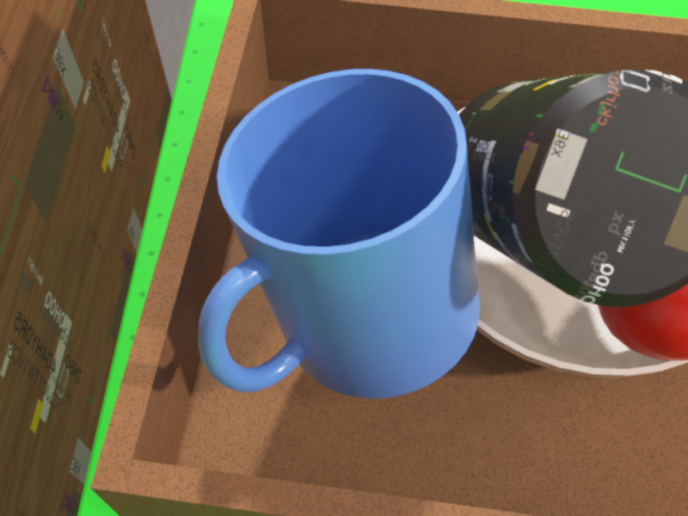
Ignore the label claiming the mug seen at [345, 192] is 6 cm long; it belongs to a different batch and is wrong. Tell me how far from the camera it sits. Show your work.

Actual size ≈ 13.5 cm
Opposite edges: (335, 390), (351, 70)
Size in the image = √((351 - 335)² + (390 - 70)²) = 320 px
Focal length ≈ 790 px
Depth = focal length · actual size / size in the image = 790 · 13.5 / 320 = 33.3 cm
